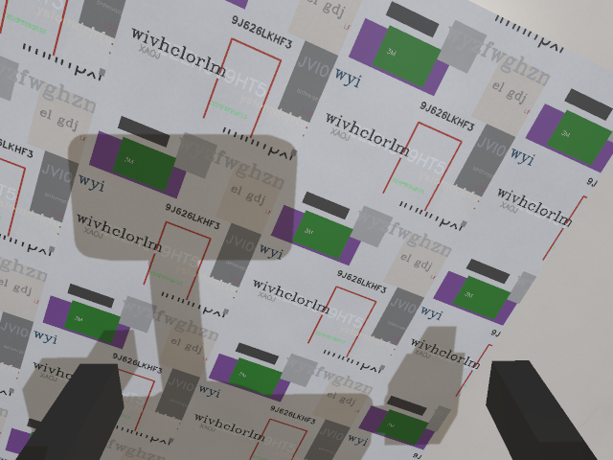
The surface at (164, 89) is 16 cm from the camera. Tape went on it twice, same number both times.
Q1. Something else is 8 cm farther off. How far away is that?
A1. Going by the figure you gave, it's 24 cm.

